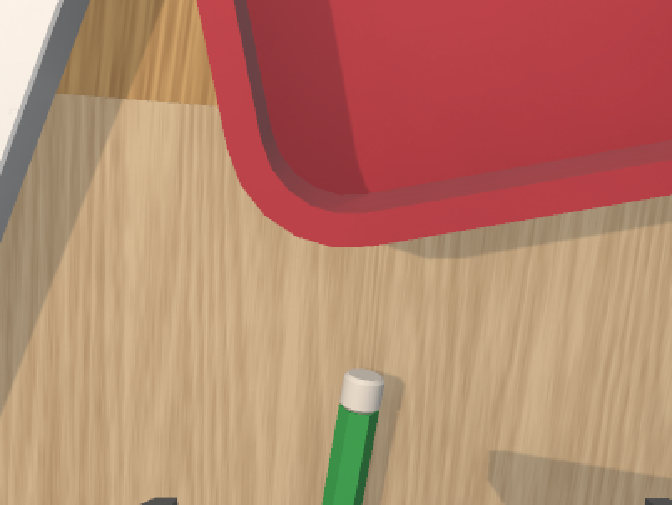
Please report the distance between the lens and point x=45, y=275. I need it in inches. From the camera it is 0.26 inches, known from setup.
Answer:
About 9 inches, going by the photo. Is 0.26 inches a typo?
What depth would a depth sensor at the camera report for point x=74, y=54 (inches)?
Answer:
approx. 9 inches
